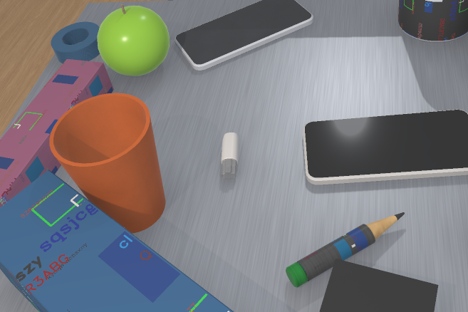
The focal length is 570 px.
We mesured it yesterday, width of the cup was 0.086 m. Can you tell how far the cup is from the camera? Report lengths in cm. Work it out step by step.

Real size = 8.6 cm (given)
Opposite edges: (81, 189), (153, 134)
Apparent size = sqrt((153 - 81)^2 + (189 - 134)^2) = 91 px
Depth = focal length * real size / apparent size = 570 * 8.6 / 91 = 53.9 cm
